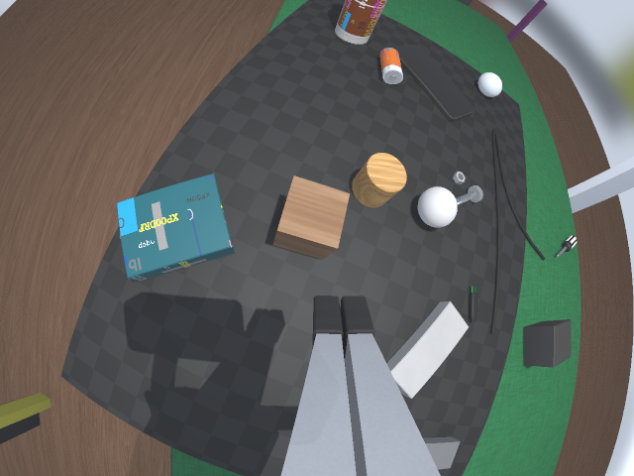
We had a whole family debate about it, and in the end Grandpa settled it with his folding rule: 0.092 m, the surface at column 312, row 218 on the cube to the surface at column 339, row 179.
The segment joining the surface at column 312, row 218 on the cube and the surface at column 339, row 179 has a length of 0.092 m.
